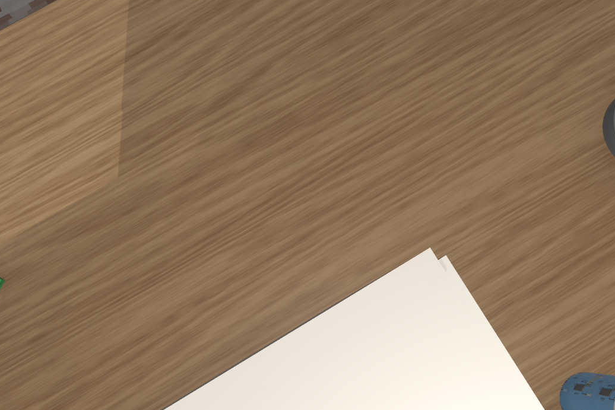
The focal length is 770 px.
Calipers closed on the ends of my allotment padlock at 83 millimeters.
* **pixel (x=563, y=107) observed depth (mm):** 819
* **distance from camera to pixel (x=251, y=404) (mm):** 267
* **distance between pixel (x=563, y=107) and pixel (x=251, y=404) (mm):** 647
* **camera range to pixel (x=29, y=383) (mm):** 755
